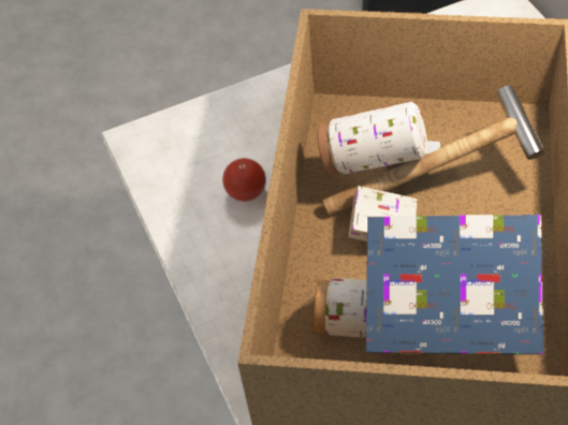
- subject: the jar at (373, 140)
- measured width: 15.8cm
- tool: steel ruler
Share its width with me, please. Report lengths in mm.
158 millimeters.
